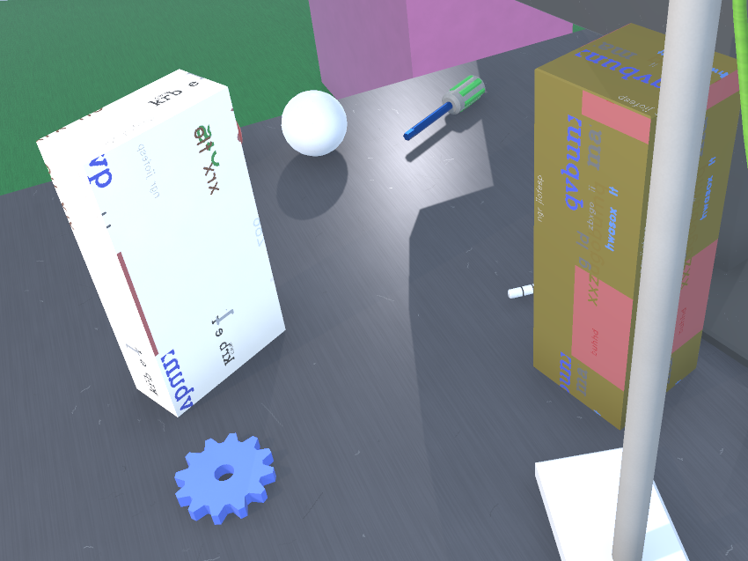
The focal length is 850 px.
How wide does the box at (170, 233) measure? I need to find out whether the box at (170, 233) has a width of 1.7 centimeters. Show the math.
Depth ≈ 49.1 cm
Edge pixels: (92, 278), (256, 211)
Apparent span = √((256 − 92)² + (278 − 211)²) = 177 px
Actual span = depth × apparent span ÷ focal length = 49.1 × 177 ÷ 850 = 10.2 cm
